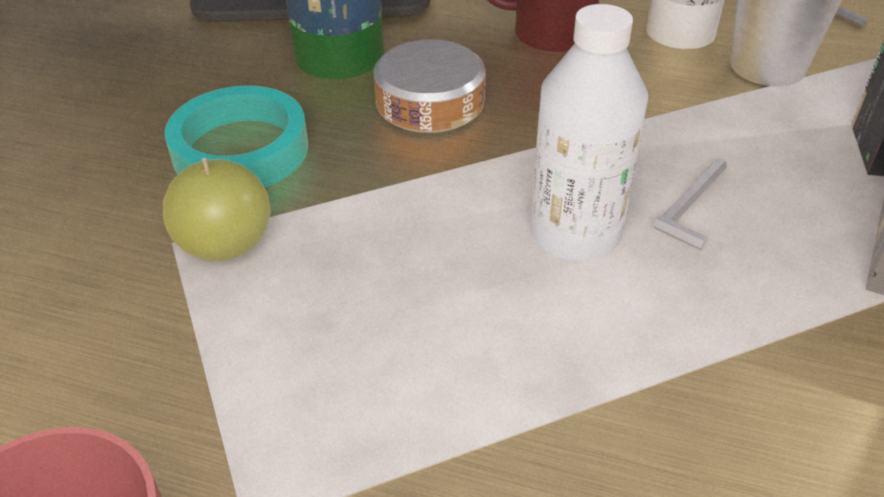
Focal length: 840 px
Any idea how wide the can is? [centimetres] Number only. 8.2
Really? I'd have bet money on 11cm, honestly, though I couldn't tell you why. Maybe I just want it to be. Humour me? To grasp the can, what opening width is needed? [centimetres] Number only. 8.2
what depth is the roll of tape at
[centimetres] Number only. 64.2
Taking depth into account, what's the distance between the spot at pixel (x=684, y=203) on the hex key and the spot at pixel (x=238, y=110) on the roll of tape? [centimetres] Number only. 33.5
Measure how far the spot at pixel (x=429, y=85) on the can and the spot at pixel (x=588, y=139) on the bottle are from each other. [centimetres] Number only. 18.4
